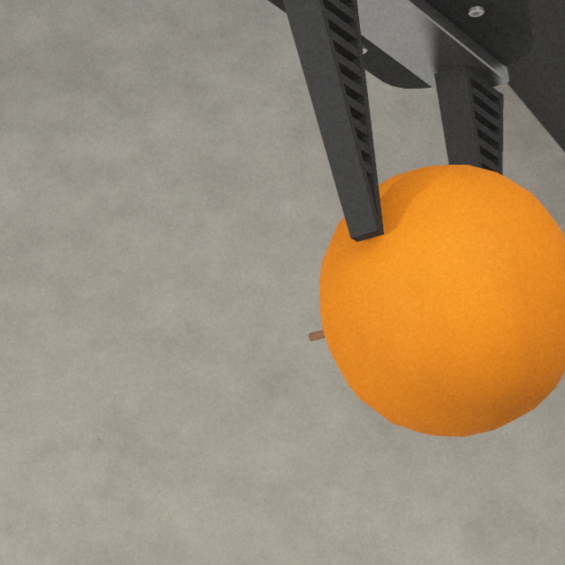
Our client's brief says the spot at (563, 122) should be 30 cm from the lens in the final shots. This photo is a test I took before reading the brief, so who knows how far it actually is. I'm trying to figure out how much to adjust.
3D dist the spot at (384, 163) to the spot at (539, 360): 150 cm
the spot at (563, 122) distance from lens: 209 cm
